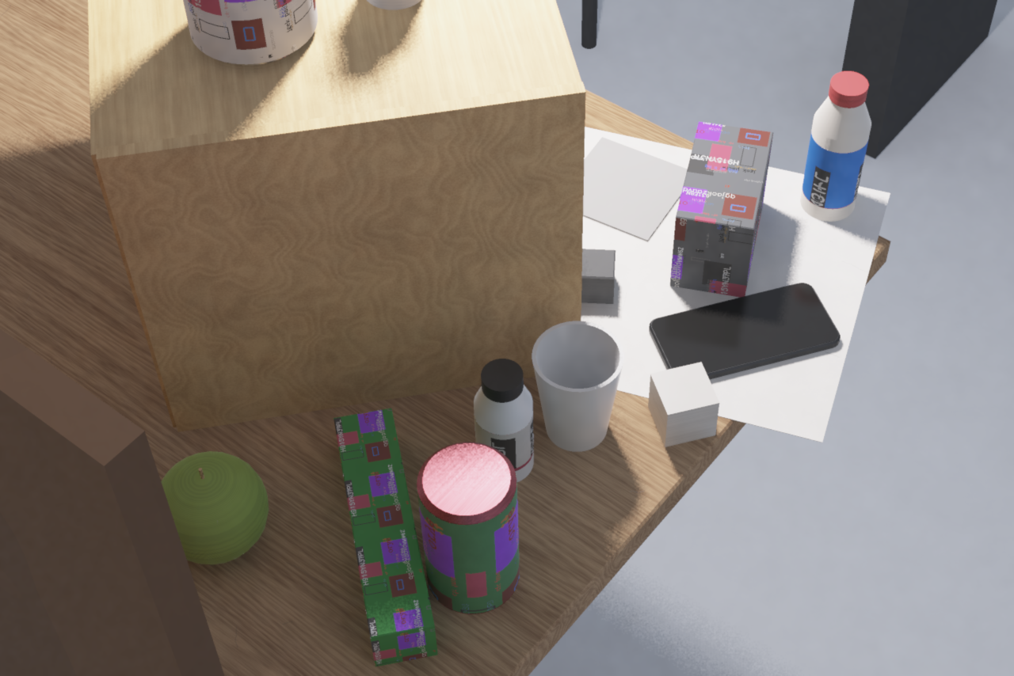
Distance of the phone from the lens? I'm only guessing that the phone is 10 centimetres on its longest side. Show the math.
True size ≈ 14.3 cm
Edges: (659, 354), (827, 313)
Size in the image = √((827 − 659)² + (354 − 313)²) = 173 px
Focal length ≈ 1590 px
Distance = focal length × true size / size in the image = 1590 × 14.3 / 173 = 131.4 cm
